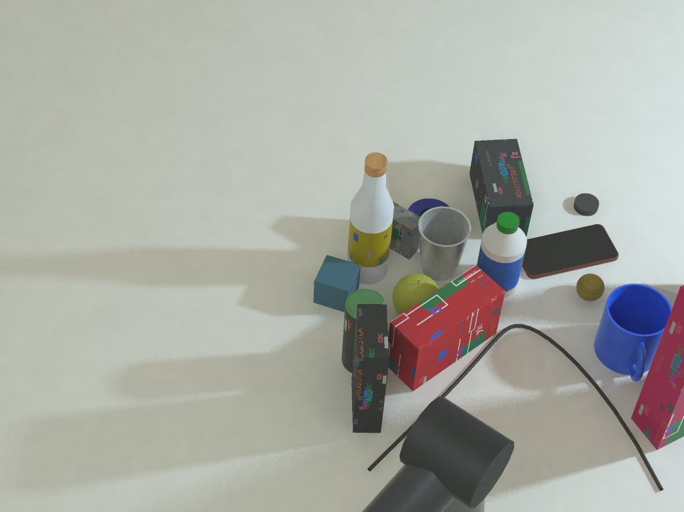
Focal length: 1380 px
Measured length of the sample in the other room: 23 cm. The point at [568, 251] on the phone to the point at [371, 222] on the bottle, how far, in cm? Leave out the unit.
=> 33
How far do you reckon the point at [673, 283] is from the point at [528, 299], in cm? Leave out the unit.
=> 22
